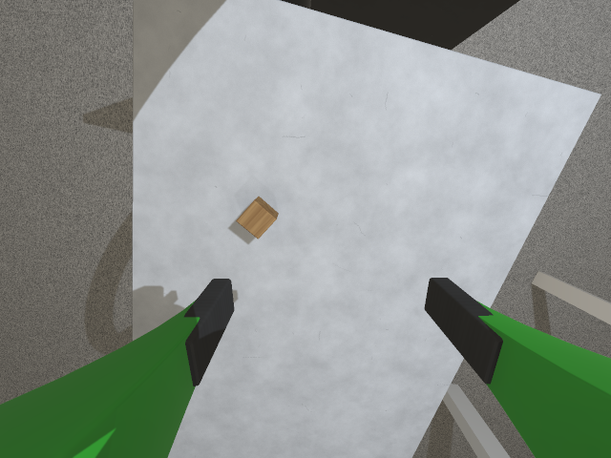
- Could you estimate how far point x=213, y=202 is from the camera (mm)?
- 332 millimeters
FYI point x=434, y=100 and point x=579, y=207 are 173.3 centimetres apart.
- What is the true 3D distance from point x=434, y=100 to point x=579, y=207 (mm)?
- 1733 millimeters
